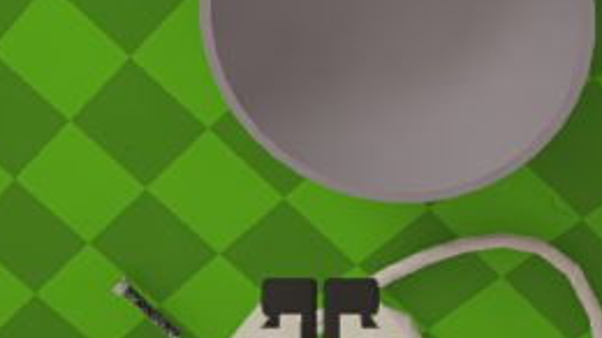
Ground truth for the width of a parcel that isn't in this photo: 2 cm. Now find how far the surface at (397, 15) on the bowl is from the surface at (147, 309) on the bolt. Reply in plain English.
That's roughly 13.4 cm.
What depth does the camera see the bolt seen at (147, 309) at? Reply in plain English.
Estimated at 32.2 cm.
